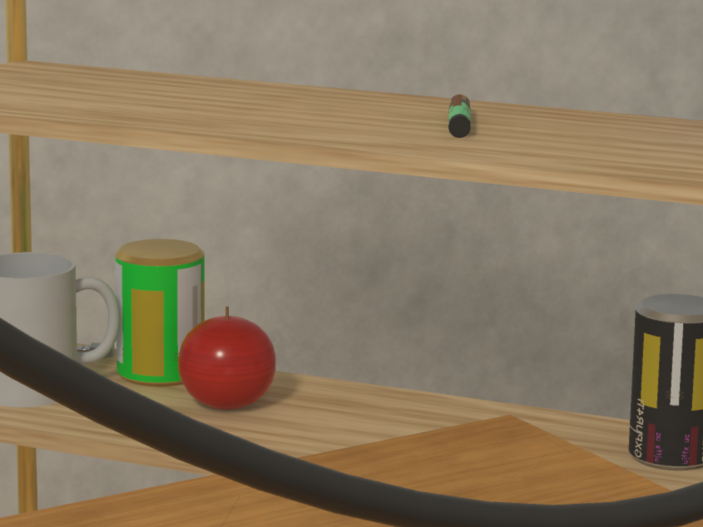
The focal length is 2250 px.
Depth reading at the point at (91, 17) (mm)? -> 2968 mm.
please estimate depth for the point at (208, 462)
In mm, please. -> 541 mm.
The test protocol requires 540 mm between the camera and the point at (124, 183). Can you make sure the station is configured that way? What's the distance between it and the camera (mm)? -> 3043 mm.
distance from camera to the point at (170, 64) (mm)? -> 3028 mm.
